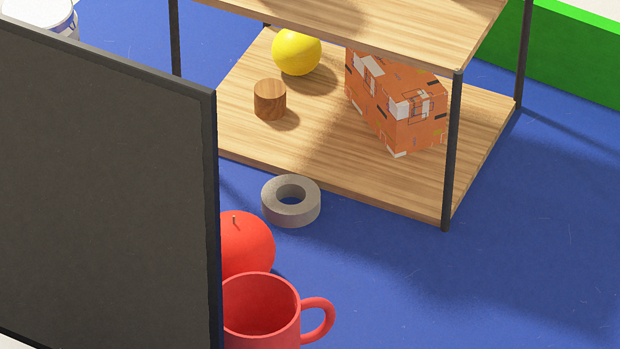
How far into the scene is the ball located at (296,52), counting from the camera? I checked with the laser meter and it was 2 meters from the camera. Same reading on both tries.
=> The camera is 2 meters from the ball located at (296,52).
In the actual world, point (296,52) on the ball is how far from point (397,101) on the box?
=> I get 0.16 meters.
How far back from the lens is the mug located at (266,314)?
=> That's 1.75 meters.
